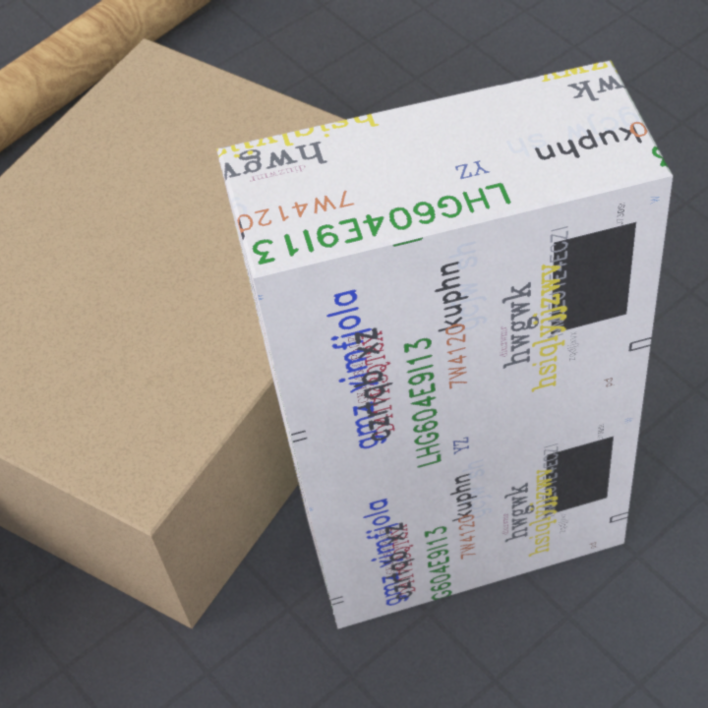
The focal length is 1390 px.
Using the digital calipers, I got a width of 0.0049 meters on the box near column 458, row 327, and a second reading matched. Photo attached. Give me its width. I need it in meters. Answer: Roughly 0.097 meters. The 0.0049 meters figure must have the wrong number or unit.
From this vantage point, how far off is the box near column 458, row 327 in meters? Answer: 0.334 meters or so.
